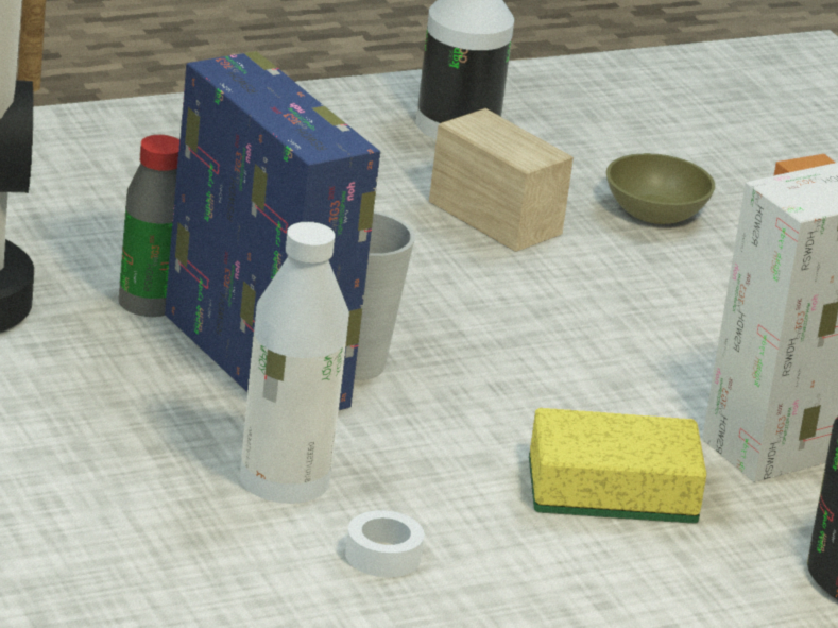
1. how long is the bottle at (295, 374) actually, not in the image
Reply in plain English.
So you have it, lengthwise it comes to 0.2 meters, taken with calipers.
0.2 meters.
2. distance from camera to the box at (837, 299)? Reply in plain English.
The camera is 2.5 meters from the box at (837, 299).
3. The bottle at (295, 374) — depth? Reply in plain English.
The depth is 2.3 meters.
